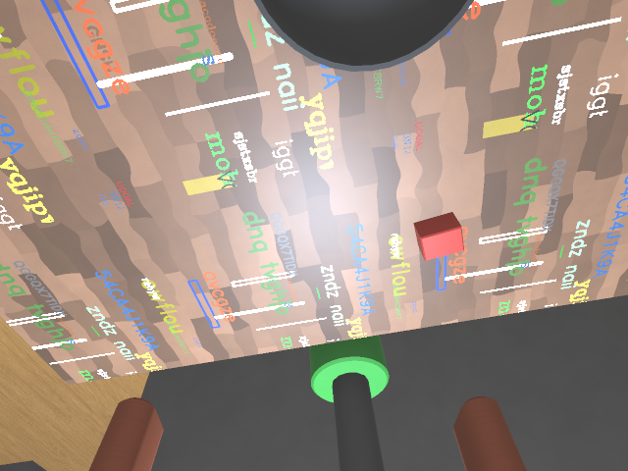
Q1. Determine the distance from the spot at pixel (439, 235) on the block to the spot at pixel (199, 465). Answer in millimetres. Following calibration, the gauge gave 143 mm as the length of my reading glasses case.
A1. 436 mm

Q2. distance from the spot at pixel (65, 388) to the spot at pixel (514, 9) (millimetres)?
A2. 2080 mm

